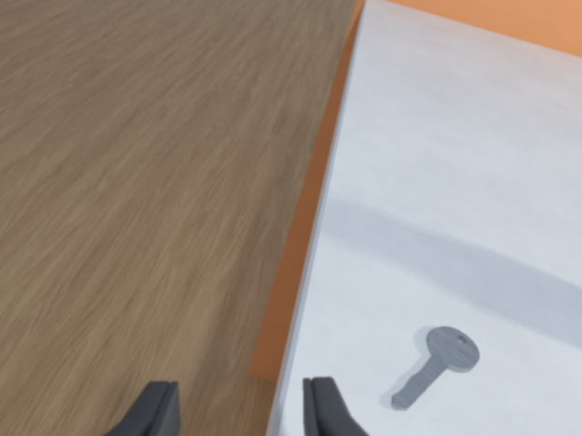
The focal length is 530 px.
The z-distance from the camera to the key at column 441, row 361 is 22 centimeters.
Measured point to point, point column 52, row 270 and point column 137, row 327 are 26 centimeters apart.
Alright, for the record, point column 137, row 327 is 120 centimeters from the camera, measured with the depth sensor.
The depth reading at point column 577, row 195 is 37 centimeters.
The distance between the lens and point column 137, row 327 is 120 centimeters.
